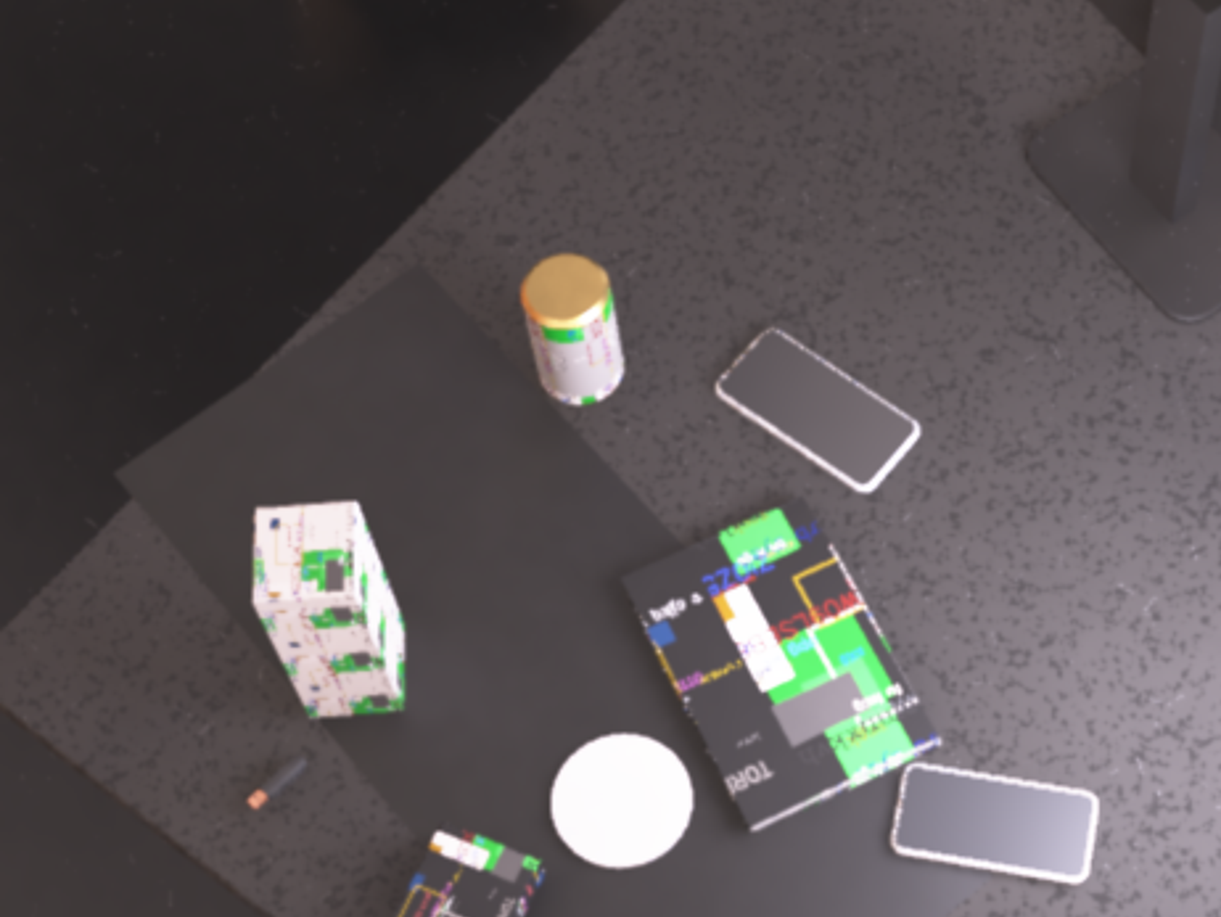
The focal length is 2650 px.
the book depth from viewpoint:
1.94 m
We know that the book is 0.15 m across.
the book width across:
0.15 m
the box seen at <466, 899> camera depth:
1.84 m
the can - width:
0.06 m
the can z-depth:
1.95 m
